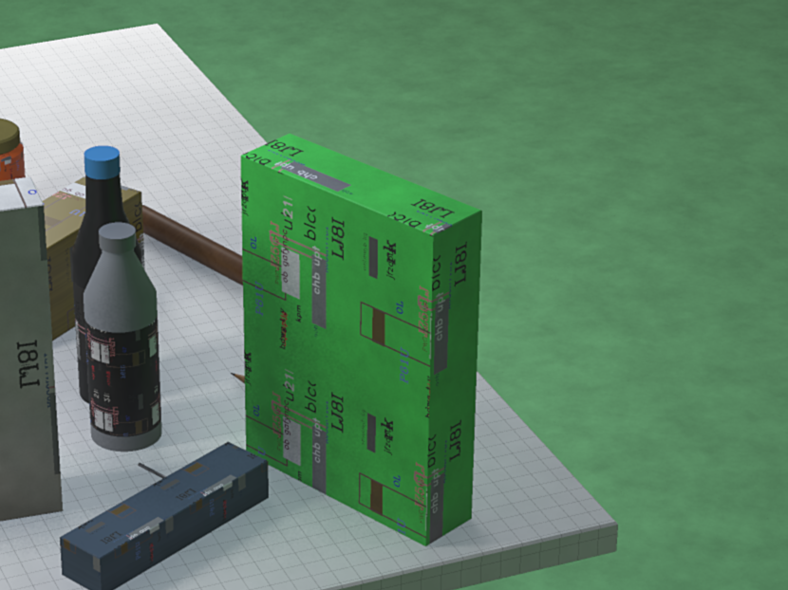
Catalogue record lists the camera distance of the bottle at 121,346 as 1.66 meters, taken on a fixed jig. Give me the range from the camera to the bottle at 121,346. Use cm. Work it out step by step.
Depth ≈ 166.0 cm (as stated)
There's nothing to calculate: the depth is 166.0 cm.
